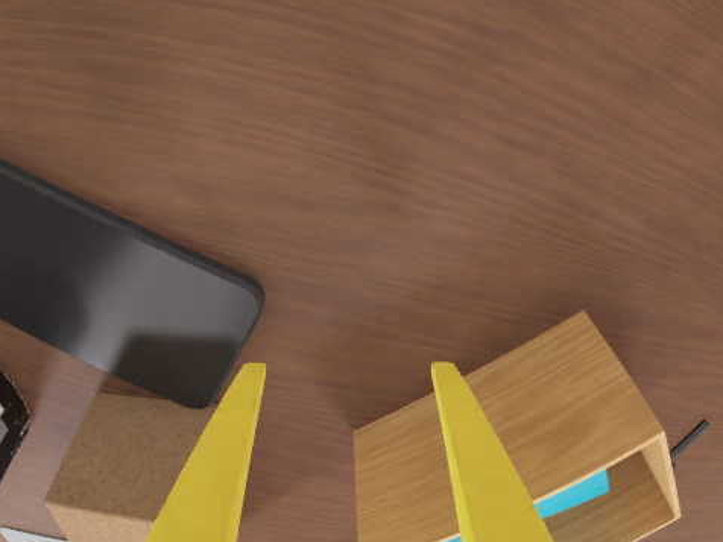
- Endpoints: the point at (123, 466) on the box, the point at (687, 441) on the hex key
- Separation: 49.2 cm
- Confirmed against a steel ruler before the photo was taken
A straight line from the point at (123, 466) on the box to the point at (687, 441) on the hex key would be 49.2 cm long.
